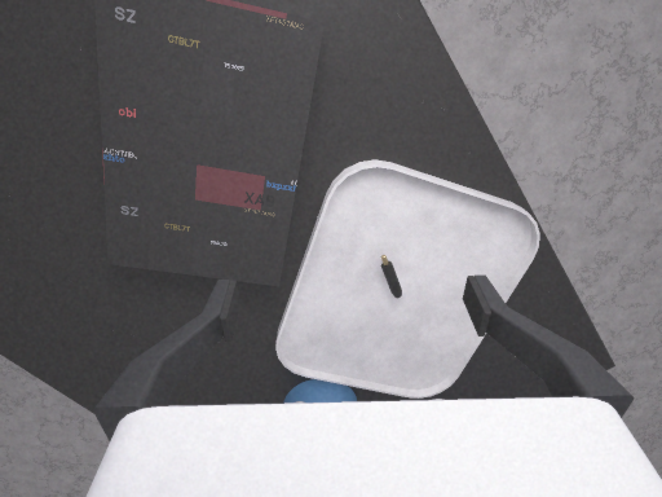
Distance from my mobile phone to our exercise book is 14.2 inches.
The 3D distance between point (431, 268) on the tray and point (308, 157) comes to 6.8 inches.
